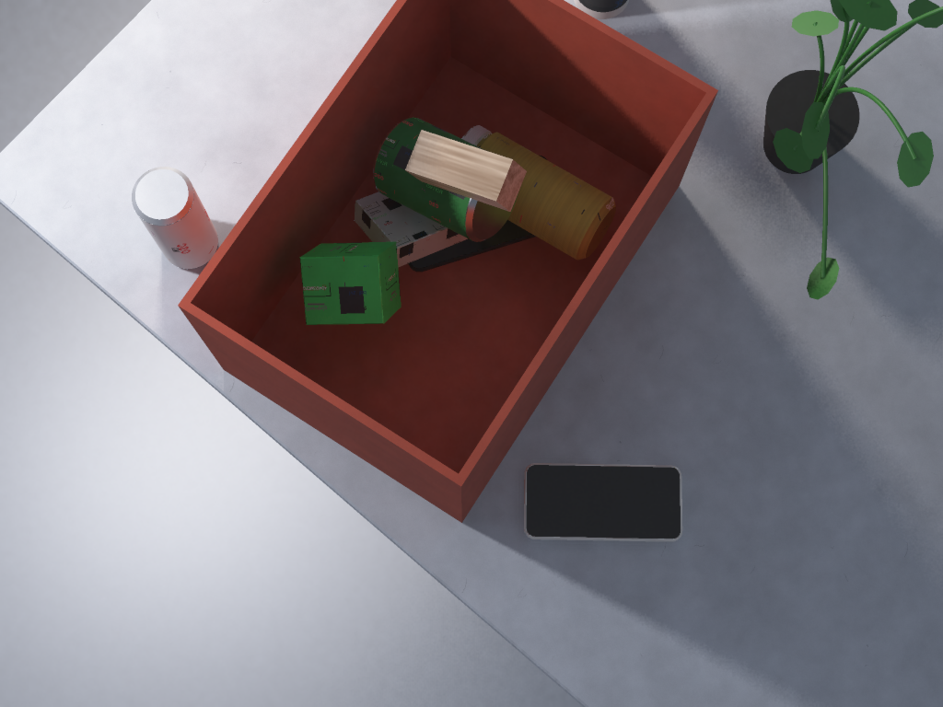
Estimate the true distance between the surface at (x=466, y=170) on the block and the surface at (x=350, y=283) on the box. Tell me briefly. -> 0.14 meters
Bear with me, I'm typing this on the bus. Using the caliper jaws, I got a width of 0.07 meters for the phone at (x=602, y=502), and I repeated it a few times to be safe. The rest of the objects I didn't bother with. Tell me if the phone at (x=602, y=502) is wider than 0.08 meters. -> Nope.
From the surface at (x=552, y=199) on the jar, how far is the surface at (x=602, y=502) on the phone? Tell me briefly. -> It comes to 0.28 meters.
